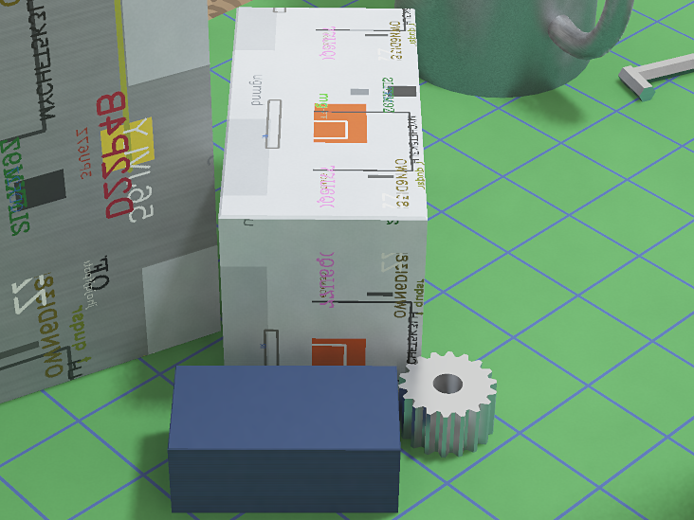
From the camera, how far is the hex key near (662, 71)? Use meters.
about 0.705 m
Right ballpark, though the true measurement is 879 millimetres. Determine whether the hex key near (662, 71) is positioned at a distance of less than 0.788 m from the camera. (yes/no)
no
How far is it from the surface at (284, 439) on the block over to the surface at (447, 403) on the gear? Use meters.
about 0.067 m
